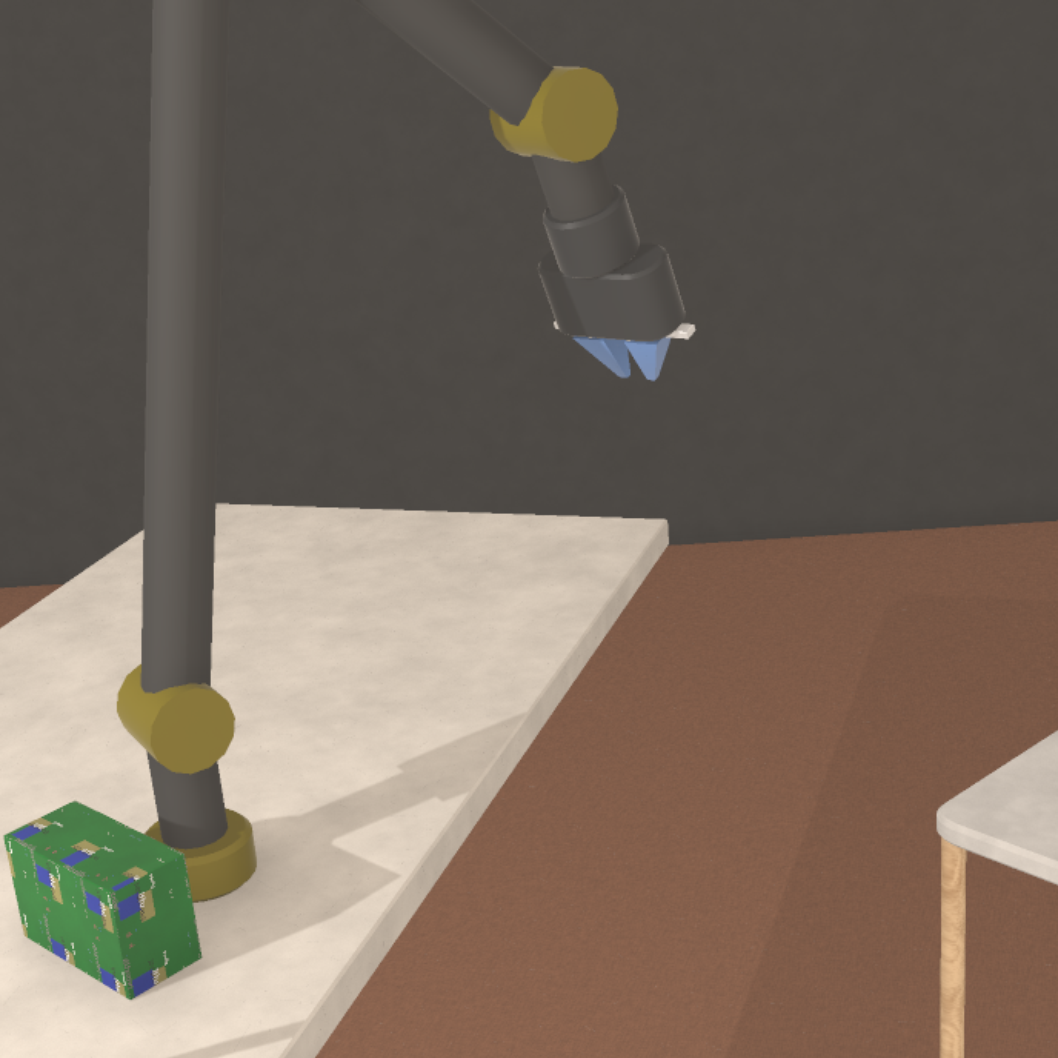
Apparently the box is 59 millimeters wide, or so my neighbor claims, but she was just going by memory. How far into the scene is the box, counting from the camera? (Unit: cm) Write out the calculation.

True size: about 9.8 cm
Edge pixels: (64, 958), (141, 832)
Apparent size = sqrt((141 - 64)^2 + (958 - 832)^2) = 148 px
Focal length: about 1730 px
Distance = focal length * true size / apparent size = 1730 * 9.8 / 148 = 114.6 cm
